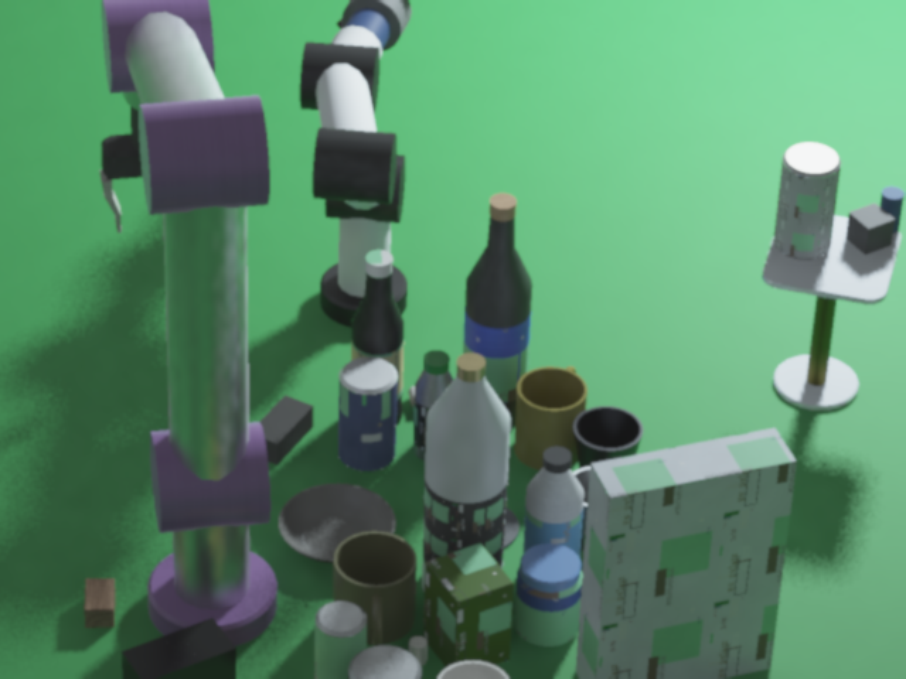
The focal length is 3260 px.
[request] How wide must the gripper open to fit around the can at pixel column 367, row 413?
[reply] Around 0.06m.
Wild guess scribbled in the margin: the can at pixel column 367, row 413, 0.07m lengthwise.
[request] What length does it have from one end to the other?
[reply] Around 0.13m.
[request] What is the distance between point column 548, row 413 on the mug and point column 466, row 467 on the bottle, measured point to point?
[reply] Around 0.28m.
